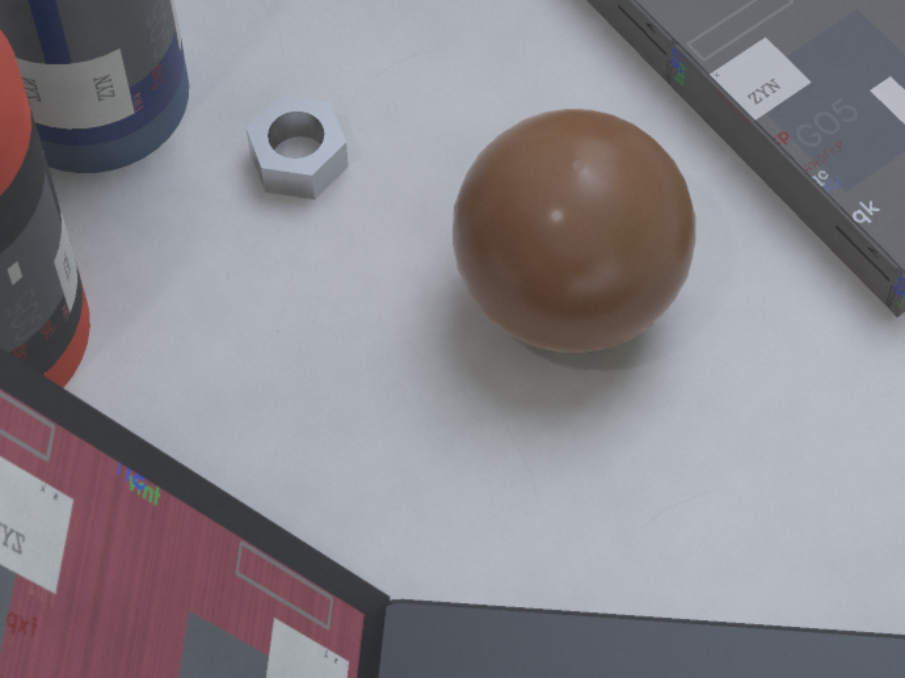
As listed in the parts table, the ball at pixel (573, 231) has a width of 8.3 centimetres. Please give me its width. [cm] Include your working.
True size = 8.3 cm (given)
Answer: 8.3 cm
